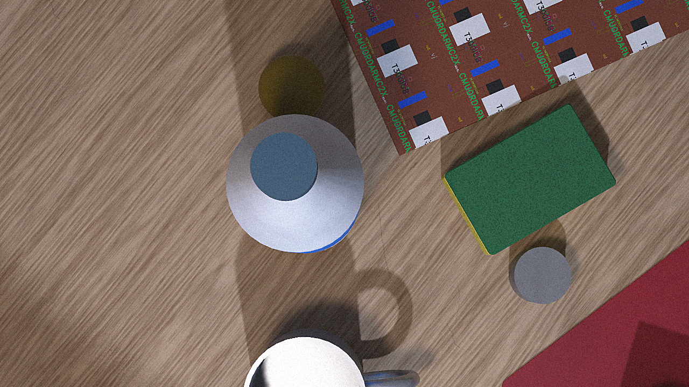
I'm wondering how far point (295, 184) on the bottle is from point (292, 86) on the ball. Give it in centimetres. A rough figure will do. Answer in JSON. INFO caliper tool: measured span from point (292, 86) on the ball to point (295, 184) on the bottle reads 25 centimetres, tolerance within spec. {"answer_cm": 25}
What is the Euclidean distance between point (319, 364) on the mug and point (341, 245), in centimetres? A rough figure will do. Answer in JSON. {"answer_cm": 8}
